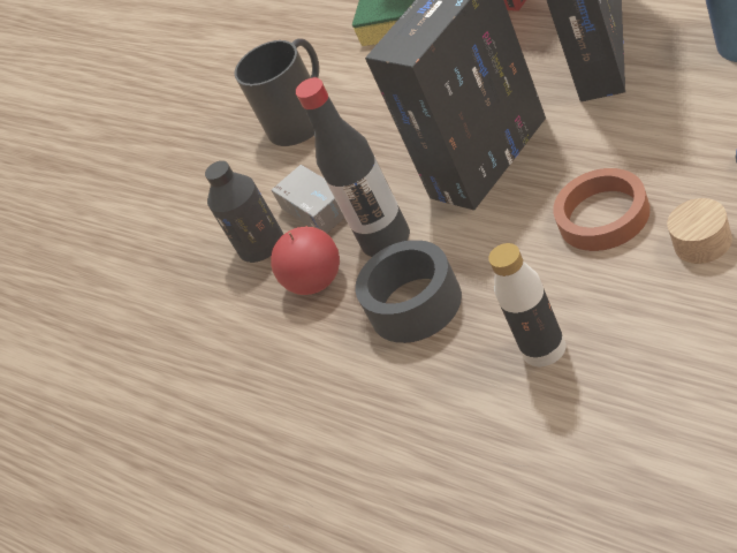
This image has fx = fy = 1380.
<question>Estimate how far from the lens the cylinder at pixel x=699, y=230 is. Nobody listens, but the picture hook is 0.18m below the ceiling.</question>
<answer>about 1.37m</answer>
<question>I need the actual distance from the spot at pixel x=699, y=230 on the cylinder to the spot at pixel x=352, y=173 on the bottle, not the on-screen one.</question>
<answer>about 0.37m</answer>
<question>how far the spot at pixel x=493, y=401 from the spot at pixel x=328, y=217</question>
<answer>about 0.36m</answer>
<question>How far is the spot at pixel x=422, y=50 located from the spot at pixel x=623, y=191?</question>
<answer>about 0.27m</answer>
